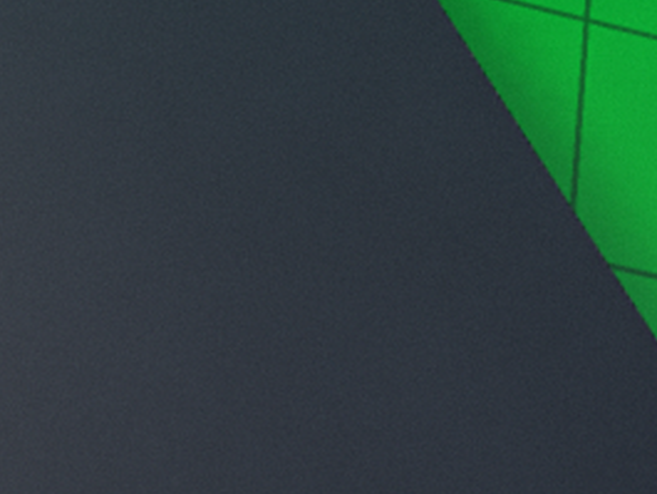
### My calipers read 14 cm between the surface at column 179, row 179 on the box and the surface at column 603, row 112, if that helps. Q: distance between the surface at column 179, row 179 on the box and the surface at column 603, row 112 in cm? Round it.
14

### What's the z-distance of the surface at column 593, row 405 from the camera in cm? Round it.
19

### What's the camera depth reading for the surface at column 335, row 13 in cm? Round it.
21

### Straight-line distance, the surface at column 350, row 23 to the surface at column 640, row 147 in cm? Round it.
11

